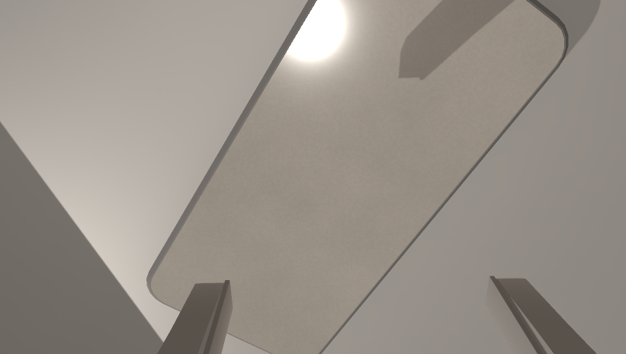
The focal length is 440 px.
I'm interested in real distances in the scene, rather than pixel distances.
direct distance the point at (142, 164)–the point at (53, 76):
0.035 meters
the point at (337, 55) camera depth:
0.119 meters
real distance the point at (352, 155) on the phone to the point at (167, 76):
0.059 meters
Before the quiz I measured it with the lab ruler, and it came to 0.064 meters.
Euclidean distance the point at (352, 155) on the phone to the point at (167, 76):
0.064 meters
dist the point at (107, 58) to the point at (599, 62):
0.155 meters
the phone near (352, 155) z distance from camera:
0.14 meters
